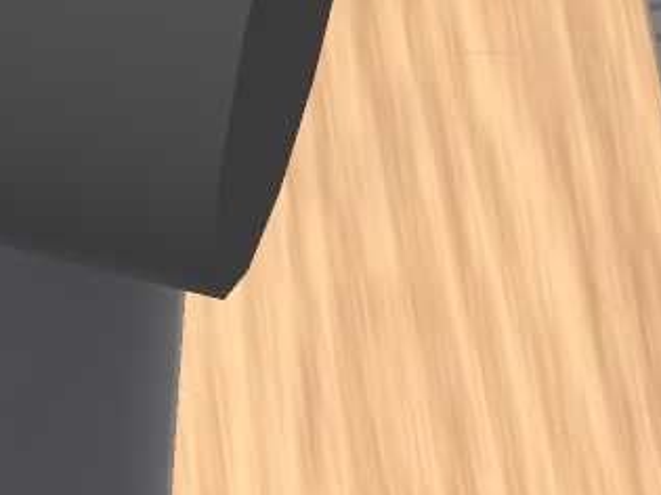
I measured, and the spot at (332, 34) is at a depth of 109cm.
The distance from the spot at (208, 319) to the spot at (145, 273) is 56cm.
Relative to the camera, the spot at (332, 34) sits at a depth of 109cm.
